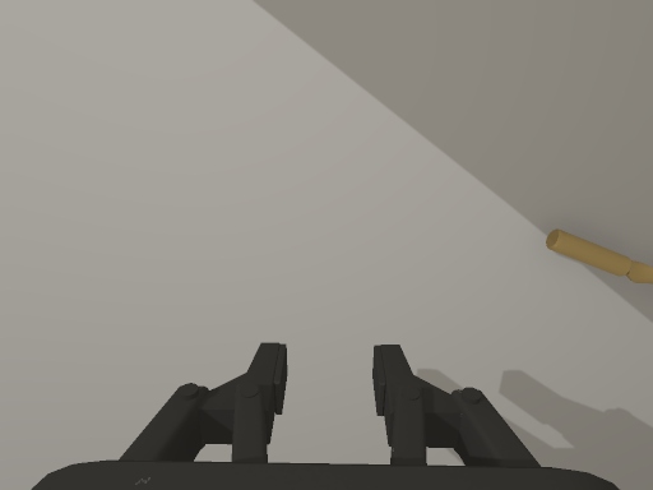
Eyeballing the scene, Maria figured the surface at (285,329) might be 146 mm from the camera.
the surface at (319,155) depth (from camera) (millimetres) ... 162
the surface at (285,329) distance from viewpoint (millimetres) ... 192
